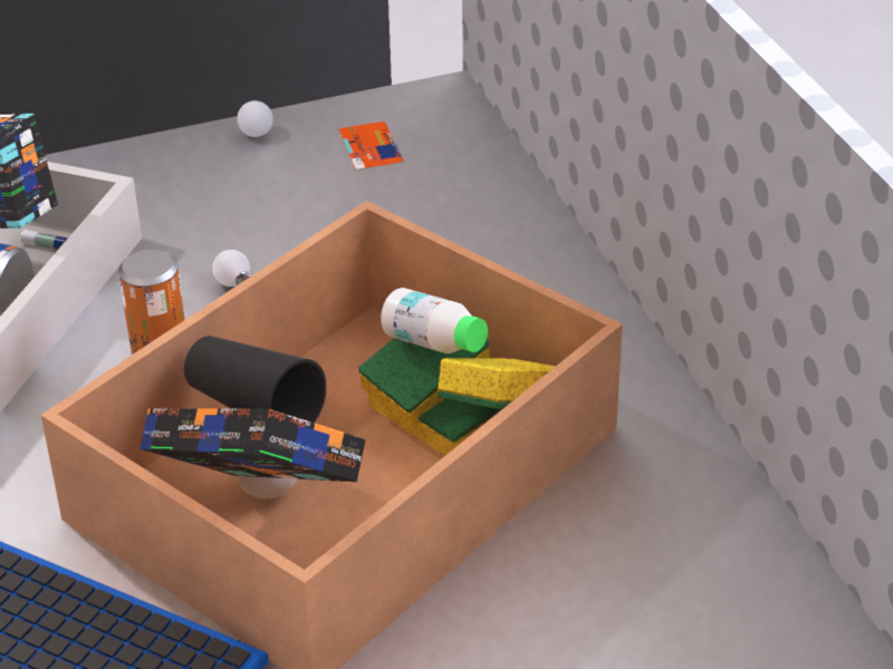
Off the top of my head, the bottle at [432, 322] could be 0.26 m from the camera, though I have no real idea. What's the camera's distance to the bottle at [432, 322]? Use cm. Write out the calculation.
Actual span ≈ 9.9 cm
Opposite edges: (383, 308), (485, 337)
Span in the image = √((485 − 383)² + (337 − 308)²) = 106 px
Focal length ≈ 1870 px
Distance = focal length × actual span ÷ span in the image = 1870 × 9.9 ÷ 106 = 174.7 cm
